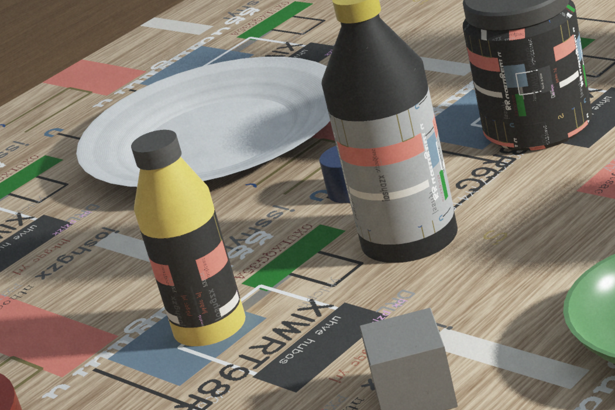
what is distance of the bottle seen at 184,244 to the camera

103.4 centimetres

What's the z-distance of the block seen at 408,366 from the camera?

93.1 centimetres

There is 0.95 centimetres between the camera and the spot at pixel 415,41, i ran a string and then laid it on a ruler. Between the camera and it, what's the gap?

Roughly 143.6 centimetres. The 0.95 centimetres figure must have the wrong number or unit.

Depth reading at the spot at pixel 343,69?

105.3 centimetres

